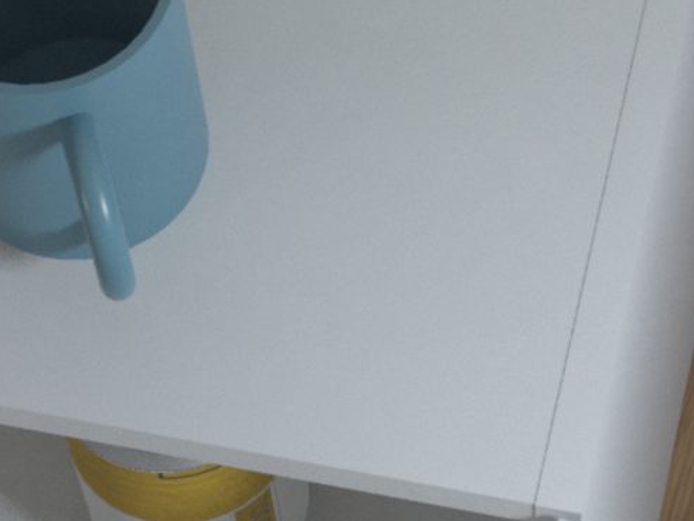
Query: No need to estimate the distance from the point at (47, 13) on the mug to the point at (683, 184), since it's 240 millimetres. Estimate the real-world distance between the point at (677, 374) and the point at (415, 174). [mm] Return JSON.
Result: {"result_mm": 345}
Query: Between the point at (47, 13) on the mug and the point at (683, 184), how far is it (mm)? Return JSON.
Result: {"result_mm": 240}
